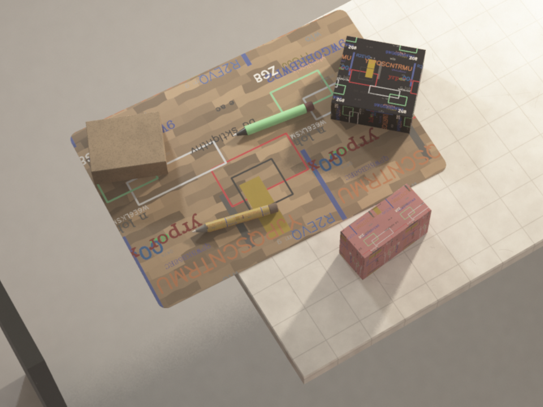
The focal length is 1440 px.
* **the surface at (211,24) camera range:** 3.21 m.
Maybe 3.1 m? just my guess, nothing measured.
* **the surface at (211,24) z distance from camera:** 3.21 m.
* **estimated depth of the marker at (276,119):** 2.2 m.
